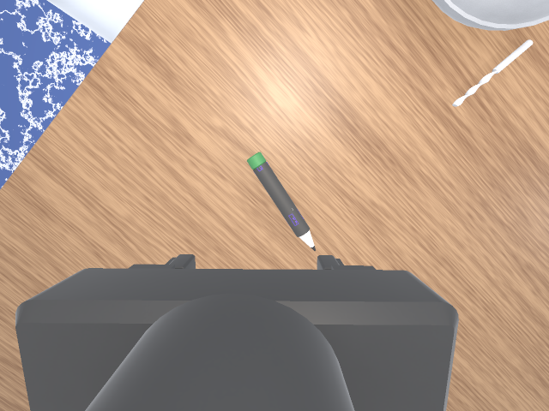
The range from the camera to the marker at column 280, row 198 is 25.3 cm.
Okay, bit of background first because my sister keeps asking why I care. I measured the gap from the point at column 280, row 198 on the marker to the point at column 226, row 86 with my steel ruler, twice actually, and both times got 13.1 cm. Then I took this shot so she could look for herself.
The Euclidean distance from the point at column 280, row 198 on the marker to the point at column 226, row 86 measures 13.1 cm.
